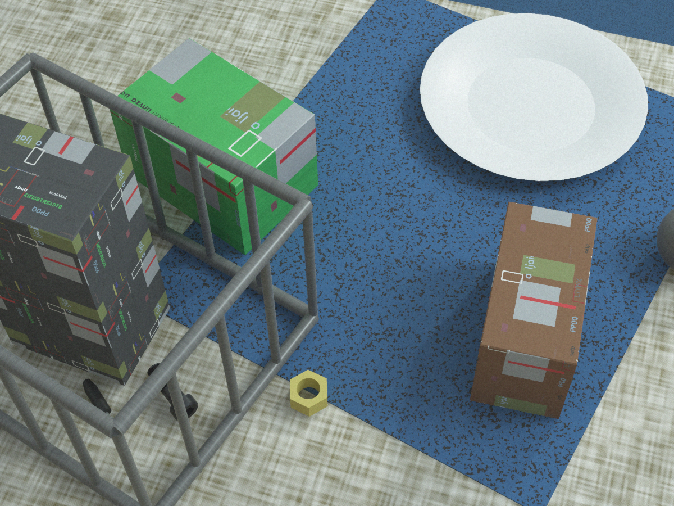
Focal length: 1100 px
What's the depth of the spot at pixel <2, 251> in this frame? 0.68 metres.
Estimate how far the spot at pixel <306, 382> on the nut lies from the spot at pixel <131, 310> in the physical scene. 0.131 metres.
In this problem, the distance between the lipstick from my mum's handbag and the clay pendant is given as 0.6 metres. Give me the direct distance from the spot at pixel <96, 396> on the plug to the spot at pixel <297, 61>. 0.356 metres.
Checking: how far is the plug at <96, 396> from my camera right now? 0.764 metres.
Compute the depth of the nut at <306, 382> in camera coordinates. 0.769 metres.
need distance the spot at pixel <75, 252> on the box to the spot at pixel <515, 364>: 0.286 metres.
